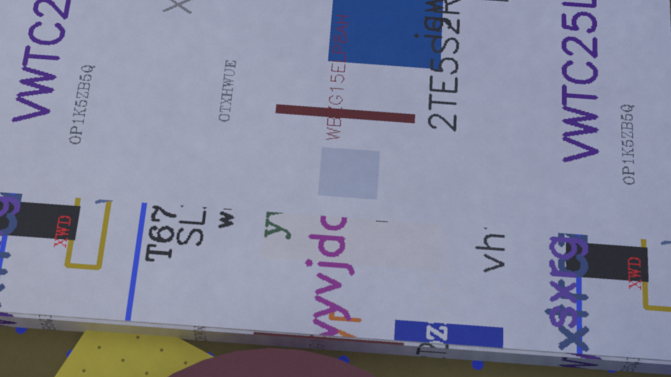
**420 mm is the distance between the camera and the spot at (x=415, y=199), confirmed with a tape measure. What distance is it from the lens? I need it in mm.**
420 mm

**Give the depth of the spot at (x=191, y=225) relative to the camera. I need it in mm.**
roughly 414 mm

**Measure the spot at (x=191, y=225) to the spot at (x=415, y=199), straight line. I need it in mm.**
roughly 68 mm

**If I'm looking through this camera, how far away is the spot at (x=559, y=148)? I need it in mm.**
roughly 429 mm

